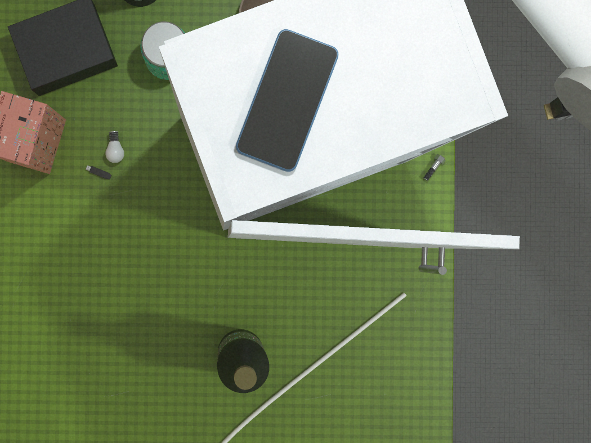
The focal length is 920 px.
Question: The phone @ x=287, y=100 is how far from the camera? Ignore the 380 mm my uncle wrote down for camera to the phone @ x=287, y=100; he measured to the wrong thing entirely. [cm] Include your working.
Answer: Actual span ≈ 14.3 cm
Opposite edges: (263, 163), (311, 37)
Span in pixels = √((311 - 263)² + (163 - 37)²) = 135 px
Depth = focal length × actual span / span in pixels = 920 × 14.3 / 135 = 97.5 cm
